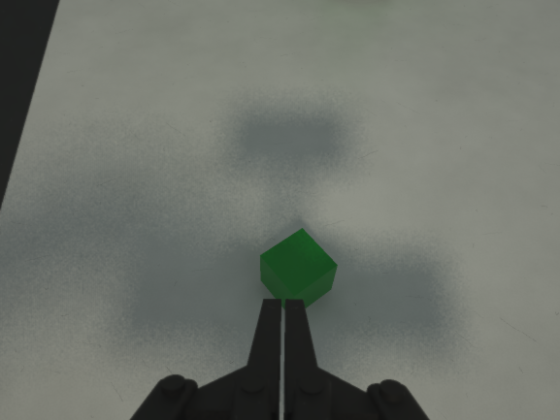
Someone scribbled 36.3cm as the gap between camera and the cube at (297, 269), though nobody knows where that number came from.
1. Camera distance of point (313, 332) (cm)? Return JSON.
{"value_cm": 20.2}
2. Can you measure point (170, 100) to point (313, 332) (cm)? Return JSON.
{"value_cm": 18.5}
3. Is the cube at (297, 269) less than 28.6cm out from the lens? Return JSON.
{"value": true}
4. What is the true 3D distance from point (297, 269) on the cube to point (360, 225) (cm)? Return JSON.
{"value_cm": 6}
